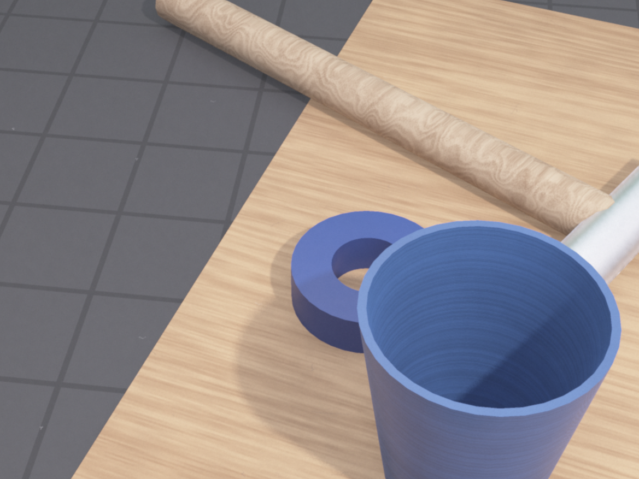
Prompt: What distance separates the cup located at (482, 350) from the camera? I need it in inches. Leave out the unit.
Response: 17.1

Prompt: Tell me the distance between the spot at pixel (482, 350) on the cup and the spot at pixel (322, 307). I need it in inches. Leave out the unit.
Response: 2.8

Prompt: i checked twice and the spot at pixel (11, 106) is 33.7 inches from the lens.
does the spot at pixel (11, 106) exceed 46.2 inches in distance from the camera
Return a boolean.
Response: false

